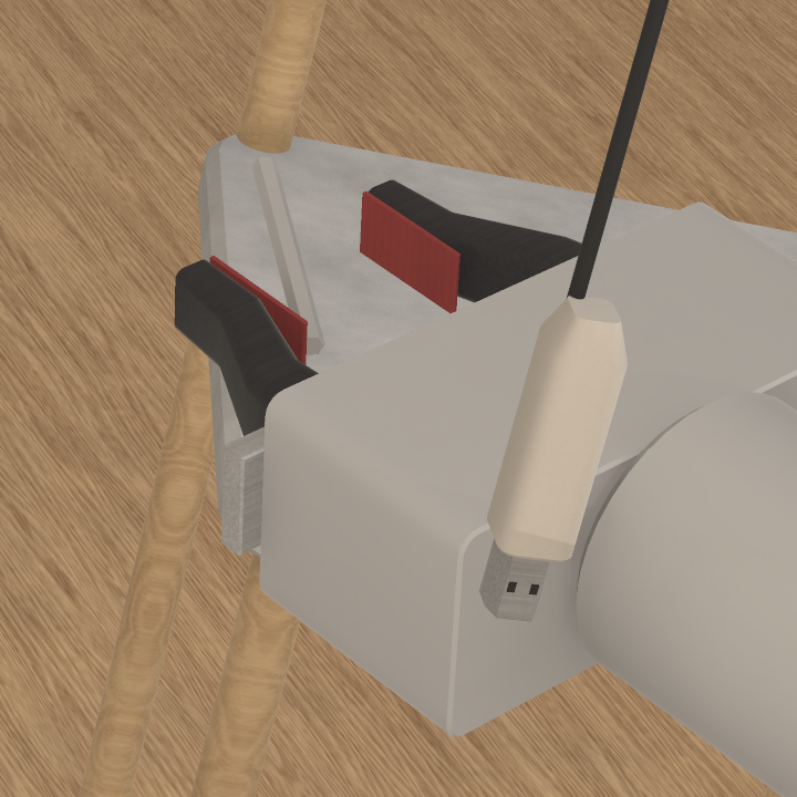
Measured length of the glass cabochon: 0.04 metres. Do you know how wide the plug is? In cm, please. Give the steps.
Depth ~ 61.9 cm
Edges: (507, 445), (595, 471)
Size in pixels = sqrt((595 - 507)**2 + (471 - 445)**2) = 92 px
Focal length ~ 4210 px
Actual size = depth * size in pixels / focal length = 61.9 * 92 / 4210 = 1.4 cm
